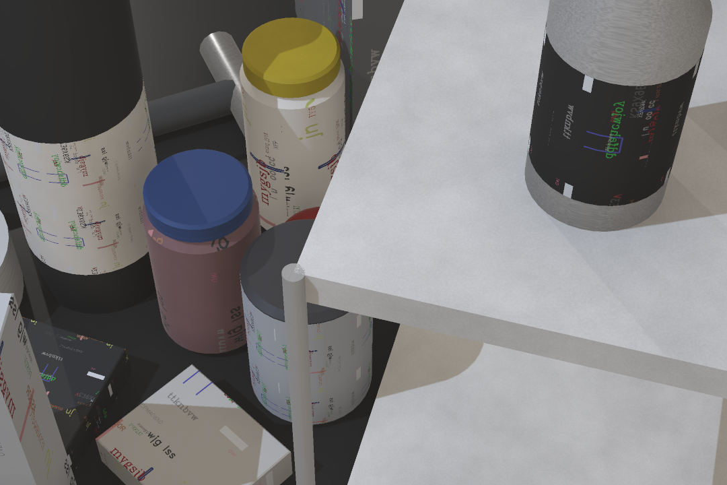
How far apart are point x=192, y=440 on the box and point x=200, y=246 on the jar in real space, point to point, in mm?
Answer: 111
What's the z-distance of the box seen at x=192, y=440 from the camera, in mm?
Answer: 743
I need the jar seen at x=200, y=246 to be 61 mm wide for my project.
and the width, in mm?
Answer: 60
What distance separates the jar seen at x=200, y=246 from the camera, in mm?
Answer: 732
